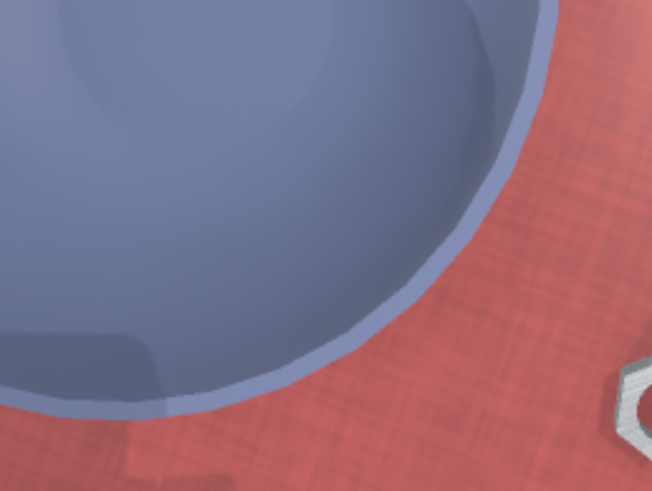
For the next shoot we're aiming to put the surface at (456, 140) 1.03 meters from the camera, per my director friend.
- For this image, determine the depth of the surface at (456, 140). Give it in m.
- 0.22 meters
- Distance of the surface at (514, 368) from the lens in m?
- 0.25 meters
